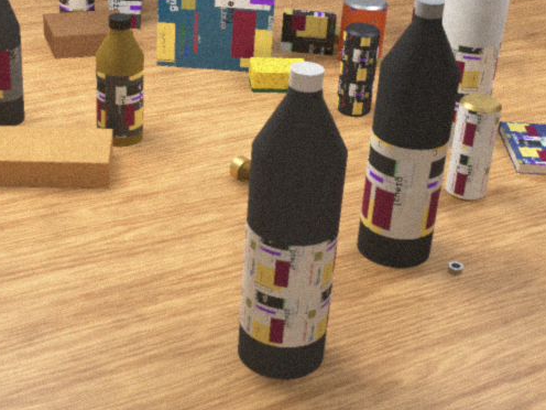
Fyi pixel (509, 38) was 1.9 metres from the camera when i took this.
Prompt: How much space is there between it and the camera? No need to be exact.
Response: It's 1.9 metres away.

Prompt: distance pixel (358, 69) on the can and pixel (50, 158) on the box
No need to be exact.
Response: Straight line: 0.48 metres.

